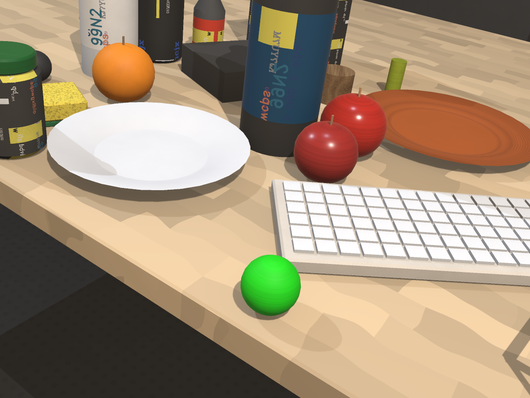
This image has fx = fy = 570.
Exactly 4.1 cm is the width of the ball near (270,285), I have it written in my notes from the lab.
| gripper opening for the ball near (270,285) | 4.1 cm |
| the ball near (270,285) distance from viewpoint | 37.8 cm |
